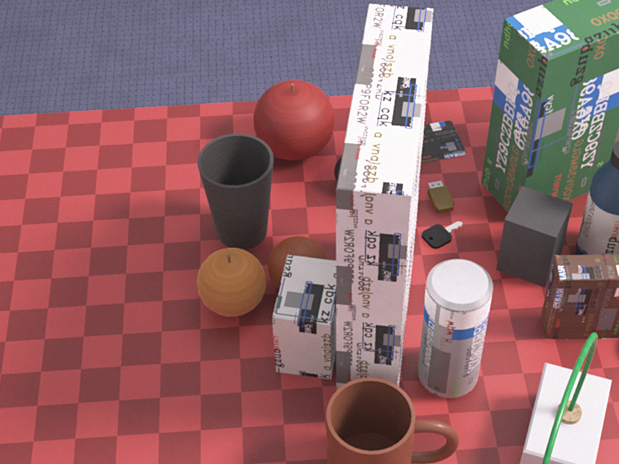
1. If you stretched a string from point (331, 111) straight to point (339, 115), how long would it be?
7.6 cm.
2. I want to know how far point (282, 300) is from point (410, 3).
178.9 cm.
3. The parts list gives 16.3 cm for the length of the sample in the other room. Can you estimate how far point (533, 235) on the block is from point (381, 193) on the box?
31.2 cm.
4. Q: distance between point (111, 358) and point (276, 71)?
153 cm.
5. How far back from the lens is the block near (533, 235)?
101.2 cm.
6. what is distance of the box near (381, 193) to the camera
74.3 cm.
